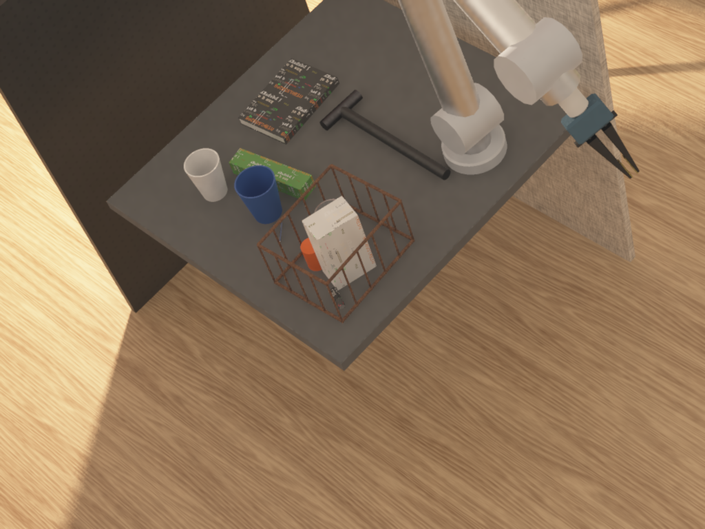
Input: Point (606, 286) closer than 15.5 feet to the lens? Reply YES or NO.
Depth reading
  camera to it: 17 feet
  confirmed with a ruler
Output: NO
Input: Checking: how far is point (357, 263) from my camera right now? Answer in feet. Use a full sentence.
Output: The scene depth at point (357, 263) is 14.2 feet.
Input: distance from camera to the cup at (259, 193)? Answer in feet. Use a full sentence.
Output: The camera sees the cup at (259, 193) at a depth of 15 feet.
